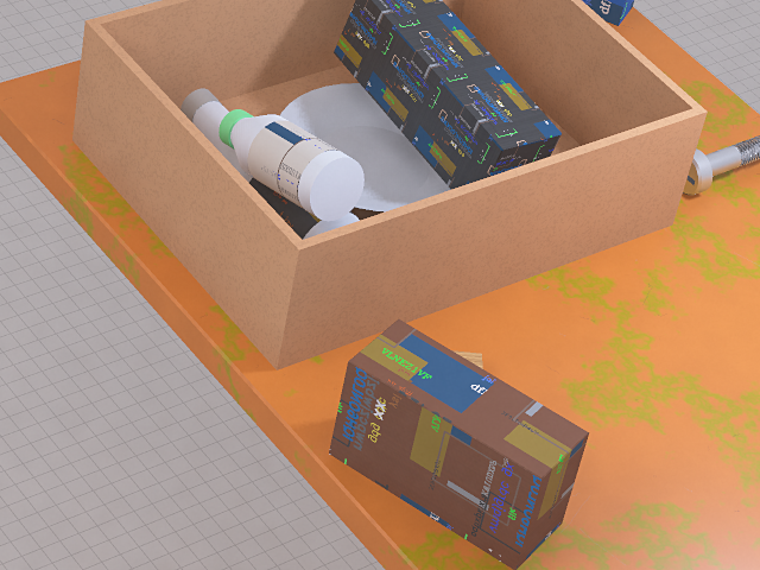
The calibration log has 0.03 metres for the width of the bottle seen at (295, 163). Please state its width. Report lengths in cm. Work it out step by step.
Actual size = 3.0 cm (your figure)
There's nothing to calculate: the width is 3.0 cm.
